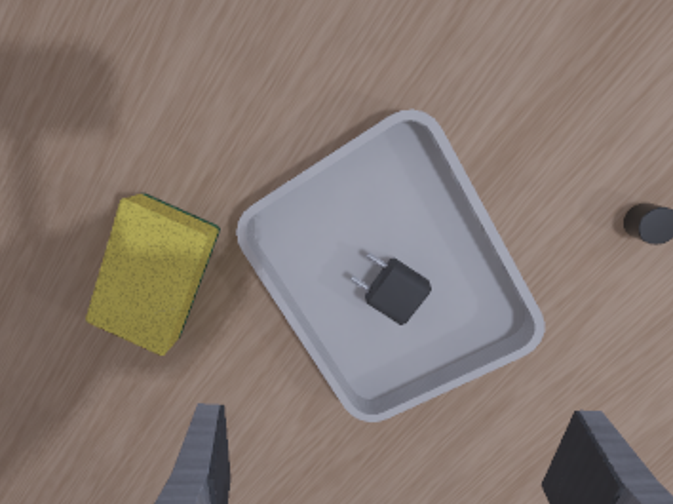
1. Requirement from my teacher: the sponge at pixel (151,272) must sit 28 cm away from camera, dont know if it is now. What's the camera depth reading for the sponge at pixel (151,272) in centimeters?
roughly 34 cm
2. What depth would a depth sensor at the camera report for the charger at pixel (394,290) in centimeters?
roughly 34.5 cm
